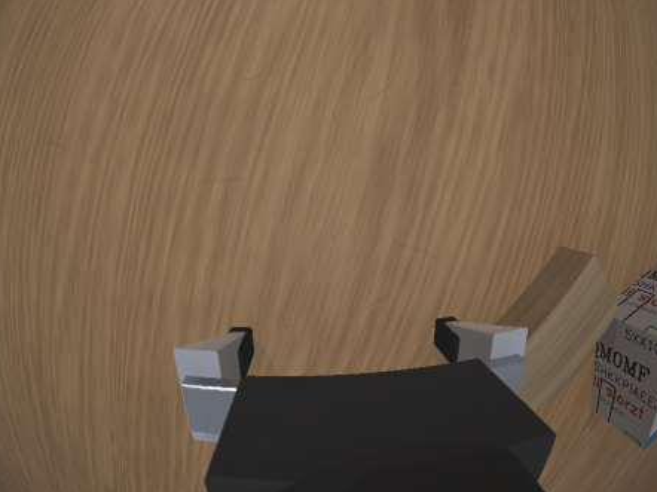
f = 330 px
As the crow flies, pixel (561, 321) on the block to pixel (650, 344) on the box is 6.6 cm.
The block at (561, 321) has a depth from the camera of 12.5 cm.
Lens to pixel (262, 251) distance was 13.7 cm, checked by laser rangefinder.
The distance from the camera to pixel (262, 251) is 13.7 cm.
